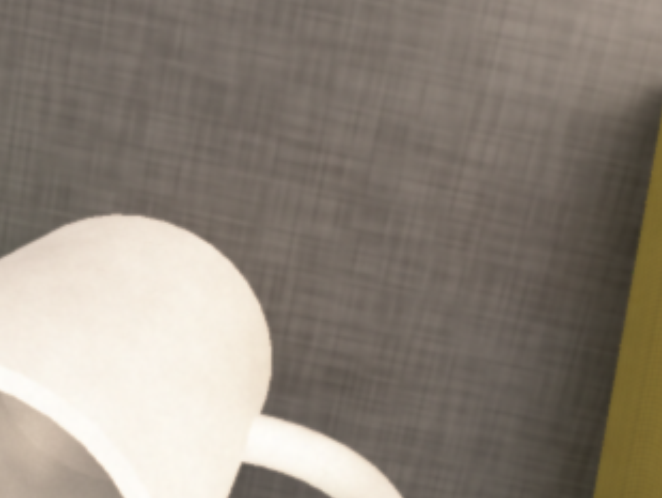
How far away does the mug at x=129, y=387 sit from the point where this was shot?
11.5cm.
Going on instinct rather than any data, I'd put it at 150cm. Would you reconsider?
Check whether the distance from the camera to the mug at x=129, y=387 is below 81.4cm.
Yes.
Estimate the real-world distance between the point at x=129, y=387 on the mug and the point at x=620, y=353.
11.3cm.
